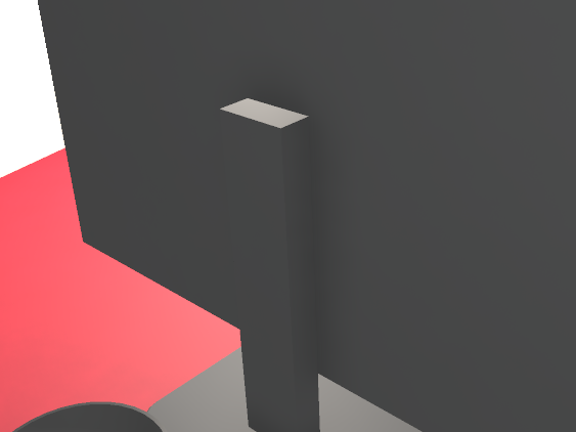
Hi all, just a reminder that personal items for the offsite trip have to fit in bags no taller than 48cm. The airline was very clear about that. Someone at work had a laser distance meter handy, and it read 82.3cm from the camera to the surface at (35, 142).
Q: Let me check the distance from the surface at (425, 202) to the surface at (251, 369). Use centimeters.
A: 15.8cm
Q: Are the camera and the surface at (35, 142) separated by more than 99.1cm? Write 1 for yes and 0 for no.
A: 0
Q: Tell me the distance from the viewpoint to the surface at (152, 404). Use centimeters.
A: 47.9cm
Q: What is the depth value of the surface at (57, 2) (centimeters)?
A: 46.8cm
